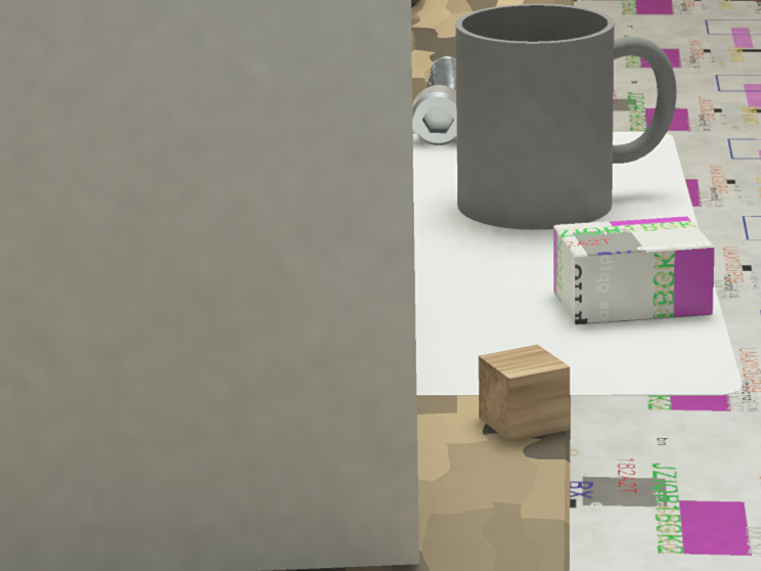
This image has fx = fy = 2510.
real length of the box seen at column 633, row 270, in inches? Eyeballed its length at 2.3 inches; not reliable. ~2.9 inches
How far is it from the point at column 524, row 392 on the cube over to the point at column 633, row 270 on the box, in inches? ~5.5 inches
